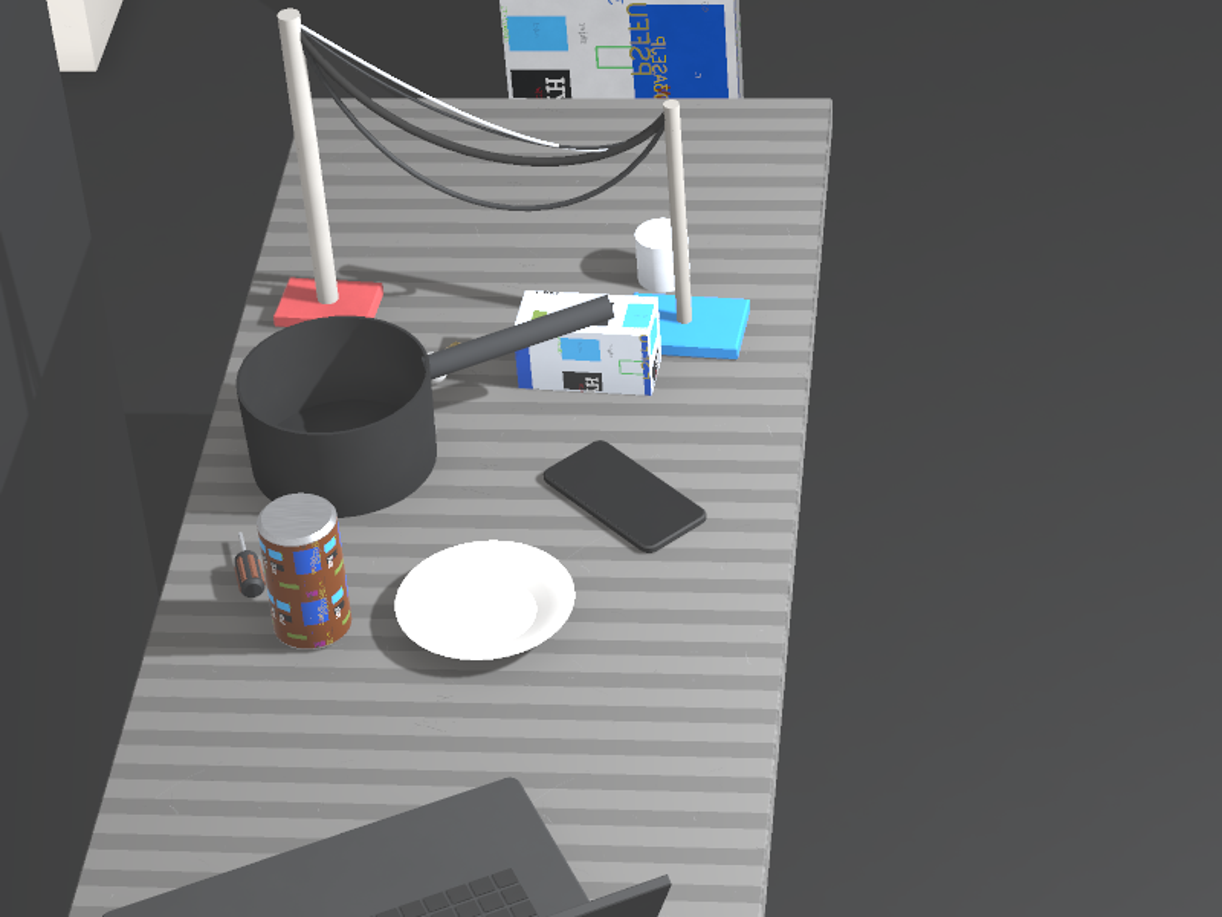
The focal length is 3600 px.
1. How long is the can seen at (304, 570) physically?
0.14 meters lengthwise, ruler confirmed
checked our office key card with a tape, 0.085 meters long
0.14 meters
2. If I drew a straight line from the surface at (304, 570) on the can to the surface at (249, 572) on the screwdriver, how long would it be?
0.13 meters
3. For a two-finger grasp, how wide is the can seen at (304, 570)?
0.07 meters
